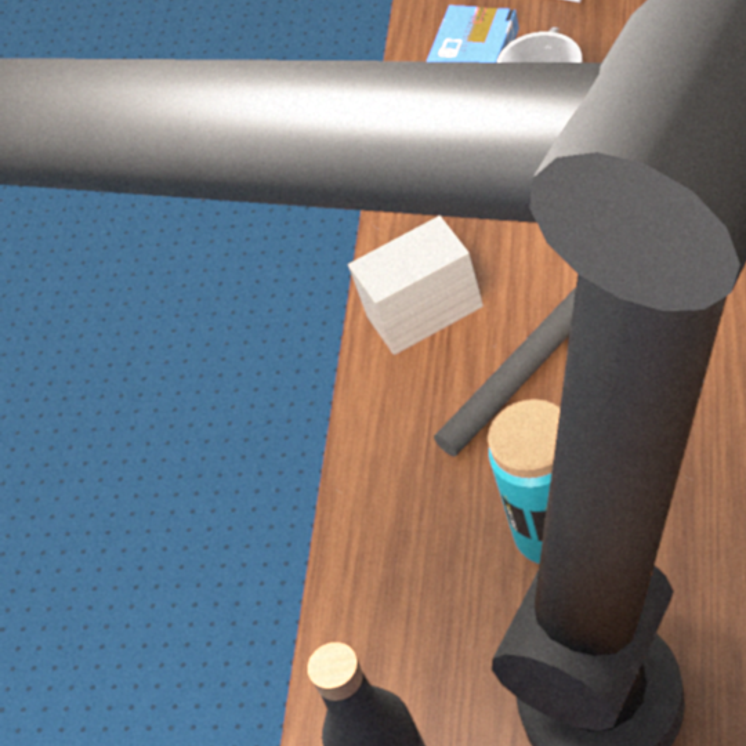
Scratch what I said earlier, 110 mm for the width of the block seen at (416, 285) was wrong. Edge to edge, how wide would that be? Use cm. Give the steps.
Depth ≈ 141.7 cm
Edges: (366, 311), (469, 257)
Size in the image = √((469 − 366)² + (311 − 257)²) = 116 px
Focal length ≈ 1670 px
Physical size = depth × size in the image / focal length = 141.7 × 116 / 1670 = 9.8 cm
